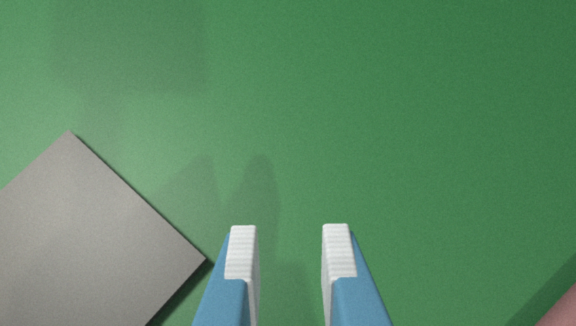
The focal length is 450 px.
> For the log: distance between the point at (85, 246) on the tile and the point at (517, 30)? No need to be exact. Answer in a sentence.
I get 23 cm.
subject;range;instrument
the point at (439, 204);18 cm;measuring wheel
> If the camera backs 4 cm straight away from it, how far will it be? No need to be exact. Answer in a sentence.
It works out to 22 cm.
